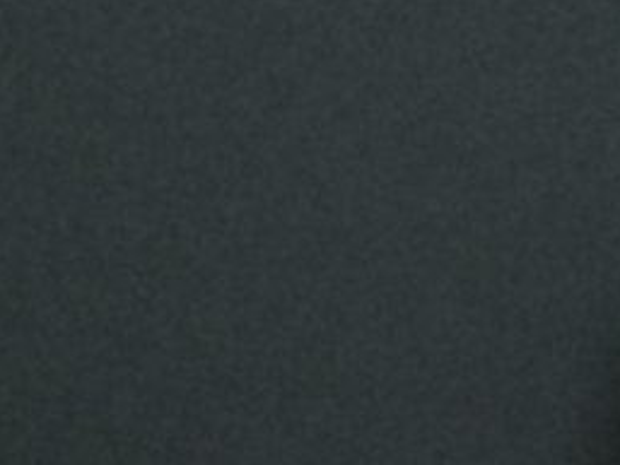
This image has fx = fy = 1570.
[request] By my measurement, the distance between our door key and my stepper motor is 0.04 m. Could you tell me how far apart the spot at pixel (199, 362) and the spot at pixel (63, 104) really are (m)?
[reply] 0.113 m
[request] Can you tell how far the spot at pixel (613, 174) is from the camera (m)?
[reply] 0.465 m
